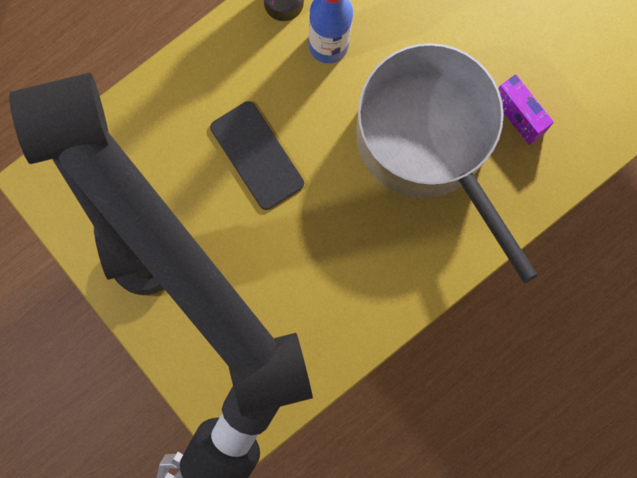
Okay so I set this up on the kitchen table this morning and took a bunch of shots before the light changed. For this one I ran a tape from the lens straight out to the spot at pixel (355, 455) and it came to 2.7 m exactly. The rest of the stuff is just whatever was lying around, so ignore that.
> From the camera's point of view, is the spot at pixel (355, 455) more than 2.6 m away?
yes
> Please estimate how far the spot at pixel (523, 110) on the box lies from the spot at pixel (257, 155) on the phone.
~0.4 m
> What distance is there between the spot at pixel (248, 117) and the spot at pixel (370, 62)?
~0.2 m
